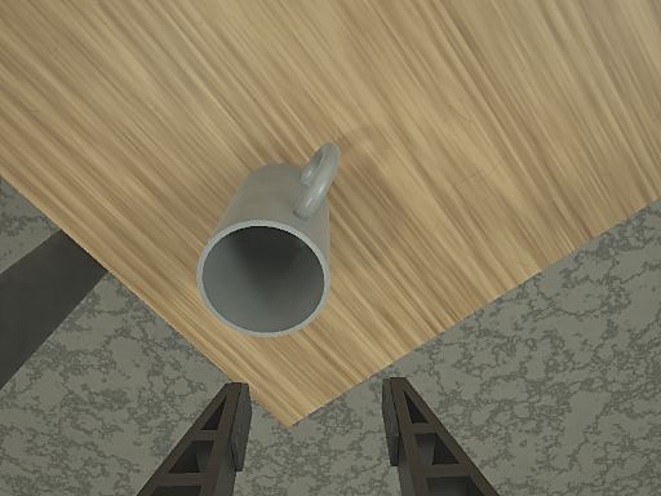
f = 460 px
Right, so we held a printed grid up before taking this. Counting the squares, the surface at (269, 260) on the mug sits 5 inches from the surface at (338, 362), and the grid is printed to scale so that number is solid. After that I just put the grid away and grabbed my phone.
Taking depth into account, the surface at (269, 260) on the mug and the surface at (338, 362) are 5 inches apart.
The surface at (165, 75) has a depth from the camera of 12 inches.
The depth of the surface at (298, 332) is 16 inches.
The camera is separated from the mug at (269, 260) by 14 inches.
